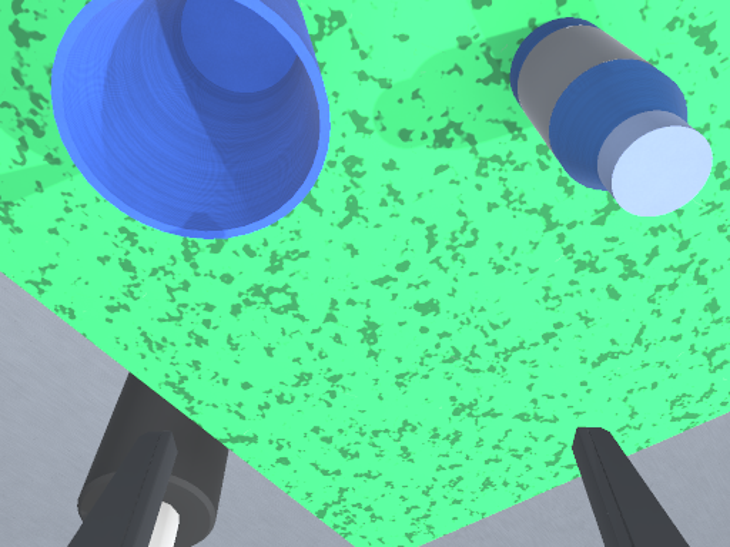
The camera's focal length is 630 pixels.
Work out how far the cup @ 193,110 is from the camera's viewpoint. ~9.9 inches.
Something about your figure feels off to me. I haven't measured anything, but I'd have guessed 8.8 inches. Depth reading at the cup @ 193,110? ~9.9 inches.
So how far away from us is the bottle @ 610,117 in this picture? ~7.9 inches.
